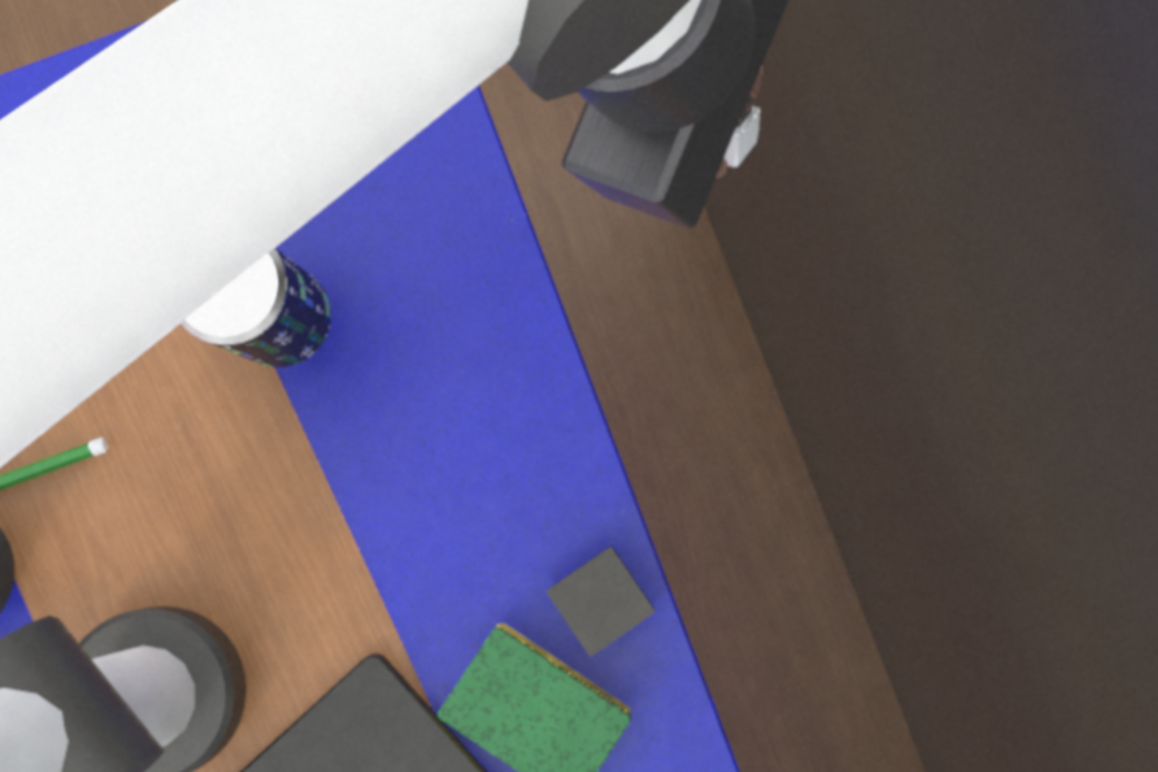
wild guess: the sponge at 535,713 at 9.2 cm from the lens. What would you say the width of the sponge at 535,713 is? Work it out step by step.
Distance from the camera ≈ 80.4 cm
Endpoints: (504, 762), (568, 667)
Size in the image = √((568 - 504)² + (762 - 667)²) = 115 px
Focal length ≈ 1340 px
Actual size = distance from the camera · size in the image / focal length = 80.4 · 115 / 1340 = 6.9 cm
